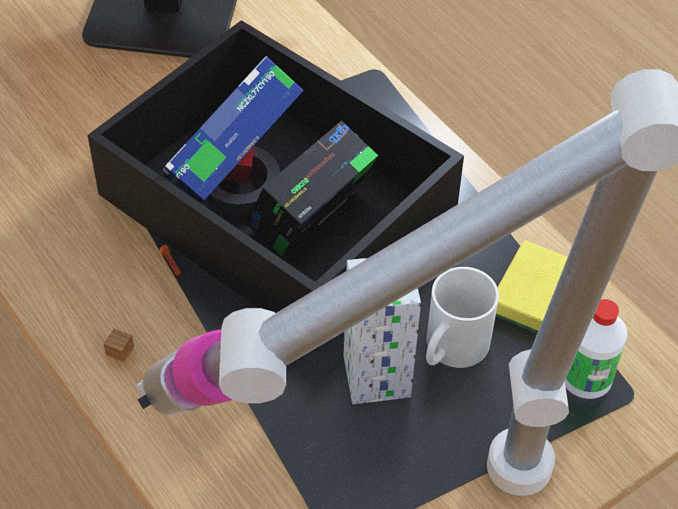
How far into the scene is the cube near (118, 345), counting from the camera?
5.6 ft
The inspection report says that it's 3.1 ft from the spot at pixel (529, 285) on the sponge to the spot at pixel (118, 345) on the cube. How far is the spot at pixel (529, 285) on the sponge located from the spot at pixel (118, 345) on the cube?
3.1 ft
